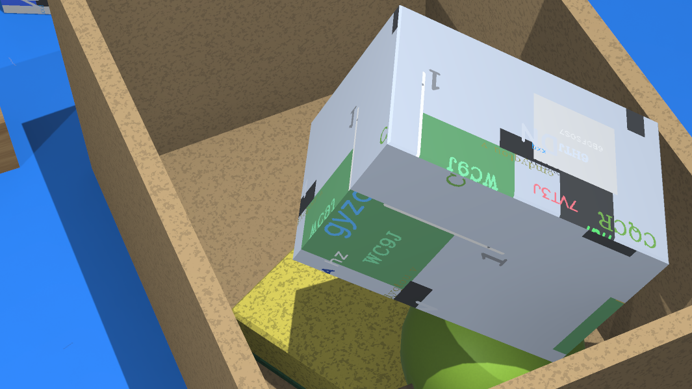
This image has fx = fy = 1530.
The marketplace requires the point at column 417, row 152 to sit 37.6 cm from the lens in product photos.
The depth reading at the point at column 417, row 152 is 50.9 cm.
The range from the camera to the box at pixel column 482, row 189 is 51.8 cm.
